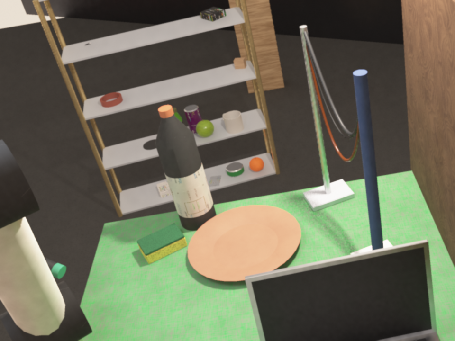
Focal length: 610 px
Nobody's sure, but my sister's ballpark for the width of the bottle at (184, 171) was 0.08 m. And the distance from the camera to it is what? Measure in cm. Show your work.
True span ≈ 8.6 cm
Endpoints: (164, 173), (201, 161)
Span in pixels = sqrt((201 - 164)^2 + (173 - 161)^2) = 39 px
Depth = focal length * true span / span in pixels = 610 * 8.6 / 39 = 134.5 cm
